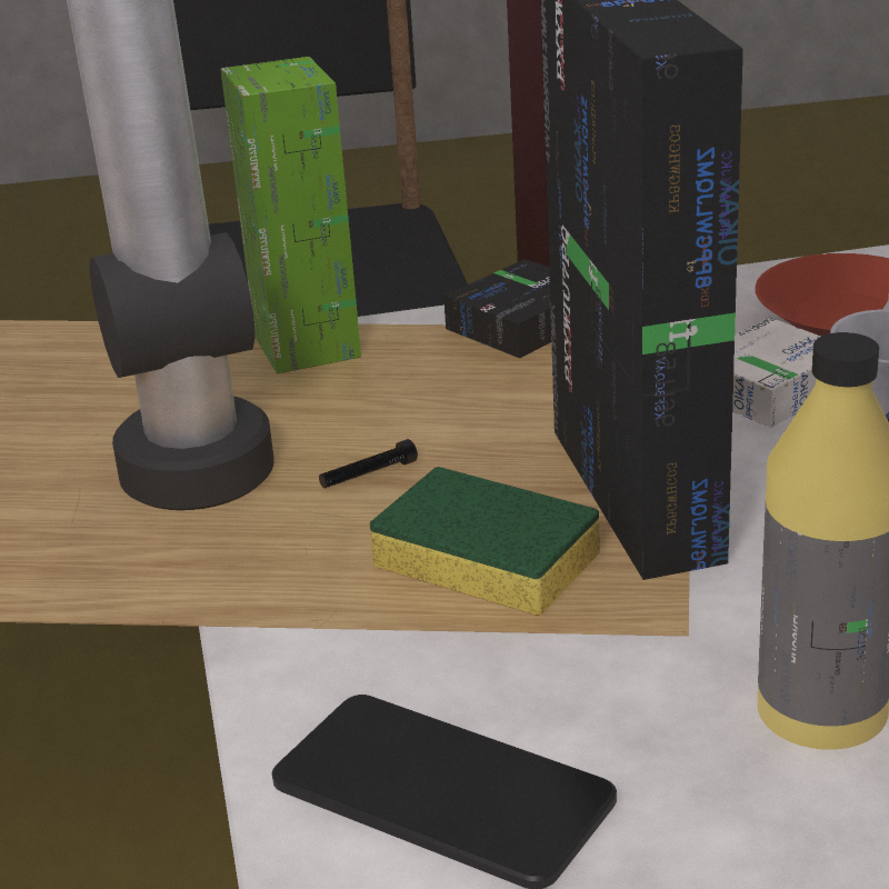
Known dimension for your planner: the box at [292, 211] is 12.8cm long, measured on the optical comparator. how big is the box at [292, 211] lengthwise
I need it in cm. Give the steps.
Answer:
Actual size = 12.8 cm (your figure)
No estimate is needed, so the answer is 12.8 cm.
